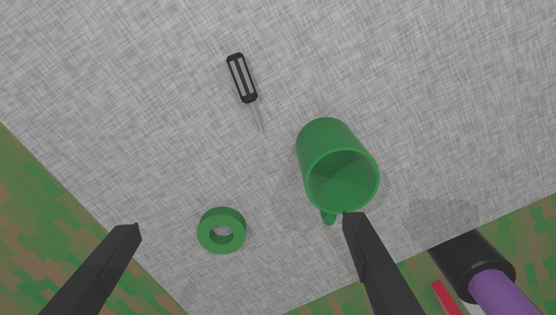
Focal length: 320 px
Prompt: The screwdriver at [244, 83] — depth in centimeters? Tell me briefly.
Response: Somewhere near 34.5 centimetres.

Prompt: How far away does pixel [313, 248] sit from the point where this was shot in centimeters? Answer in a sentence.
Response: The depth is 46.3 centimetres.

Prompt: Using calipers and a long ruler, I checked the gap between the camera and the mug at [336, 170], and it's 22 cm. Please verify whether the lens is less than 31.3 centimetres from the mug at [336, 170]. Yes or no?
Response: yes

